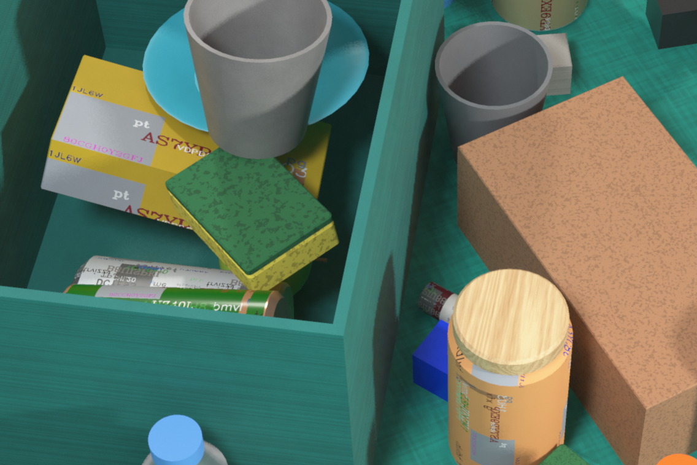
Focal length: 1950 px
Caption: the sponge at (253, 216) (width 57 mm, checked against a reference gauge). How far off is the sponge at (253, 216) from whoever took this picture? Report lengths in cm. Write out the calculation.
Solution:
Actual size = 5.7 cm (from the question)
Endpoints: (211, 249), (292, 175)
Size in the image = √((292 - 211)² + (249 - 175)²) = 110 px
Distance = focal length · actual size / size in the image = 1950 · 5.7 / 110 = 101.0 cm
